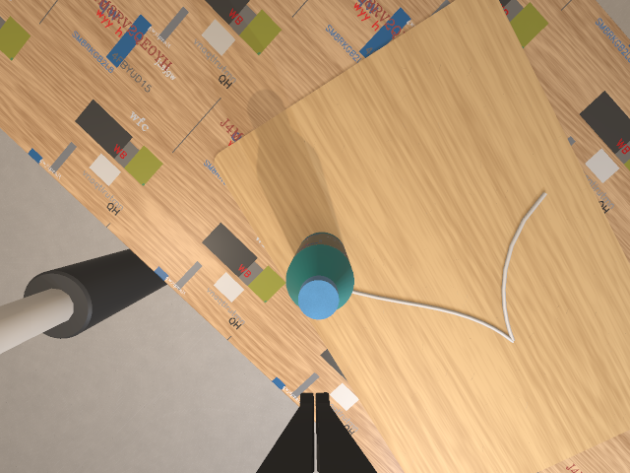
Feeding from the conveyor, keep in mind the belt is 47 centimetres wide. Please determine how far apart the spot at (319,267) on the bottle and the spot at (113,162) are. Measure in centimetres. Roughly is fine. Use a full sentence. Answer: Measured in 3D, the distance from the spot at (319,267) on the bottle to the spot at (113,162) is 31 centimetres.
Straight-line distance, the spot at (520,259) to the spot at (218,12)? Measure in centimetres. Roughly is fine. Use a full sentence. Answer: Measured point to point, the spot at (520,259) and the spot at (218,12) are 47 centimetres apart.
